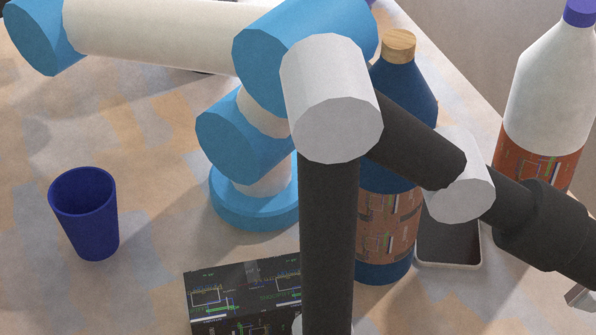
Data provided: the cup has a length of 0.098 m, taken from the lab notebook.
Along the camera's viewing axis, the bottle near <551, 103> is 0.694 m out.
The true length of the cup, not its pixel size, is 0.098 m.
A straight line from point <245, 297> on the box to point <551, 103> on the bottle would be 0.32 m long.
